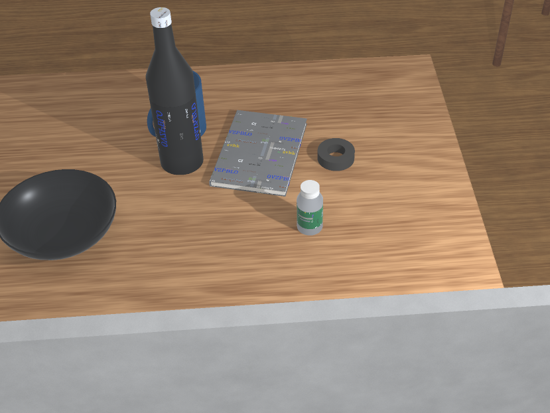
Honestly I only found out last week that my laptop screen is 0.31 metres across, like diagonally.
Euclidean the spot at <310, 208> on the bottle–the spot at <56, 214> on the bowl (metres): 0.4
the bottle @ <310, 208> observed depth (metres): 1.3
